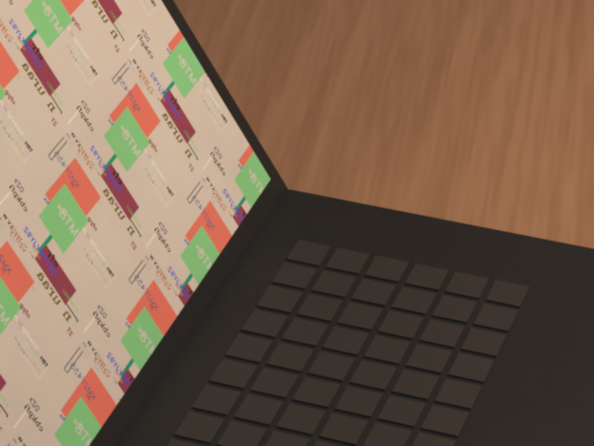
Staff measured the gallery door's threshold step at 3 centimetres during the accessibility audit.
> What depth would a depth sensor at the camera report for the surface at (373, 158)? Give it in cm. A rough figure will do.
114 centimetres.
